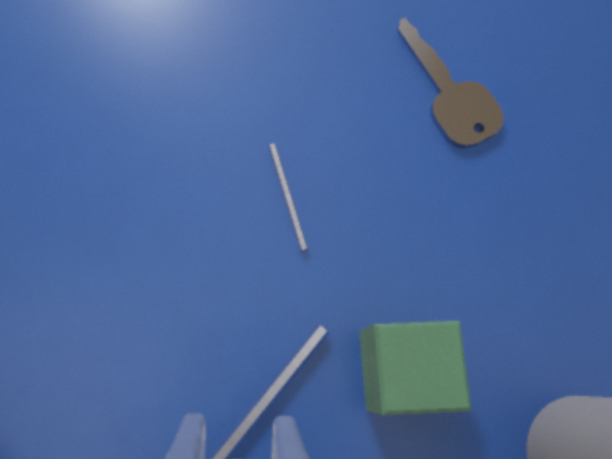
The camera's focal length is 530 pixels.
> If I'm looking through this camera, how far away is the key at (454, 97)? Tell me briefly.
20.1 cm, roughly.
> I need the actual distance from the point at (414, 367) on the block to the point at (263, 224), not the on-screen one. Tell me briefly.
About 7 cm.
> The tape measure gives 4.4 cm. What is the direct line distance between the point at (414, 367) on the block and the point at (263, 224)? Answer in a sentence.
The answer is 4.4 cm.
